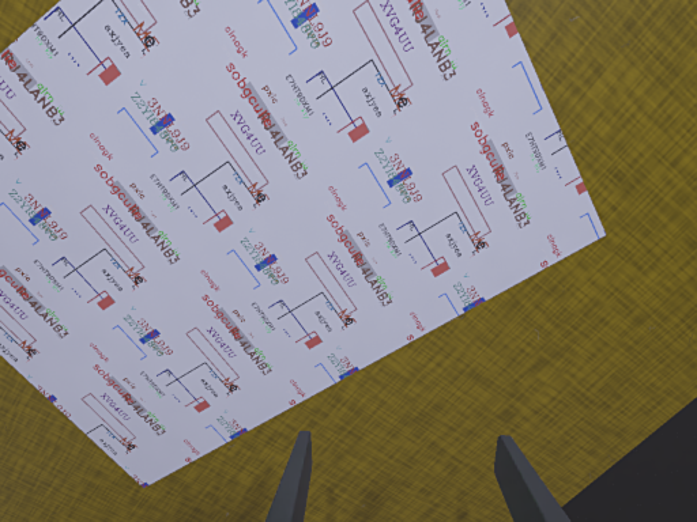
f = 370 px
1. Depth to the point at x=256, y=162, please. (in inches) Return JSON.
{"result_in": 6.5}
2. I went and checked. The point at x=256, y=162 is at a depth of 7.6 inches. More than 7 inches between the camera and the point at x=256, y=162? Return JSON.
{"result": true}
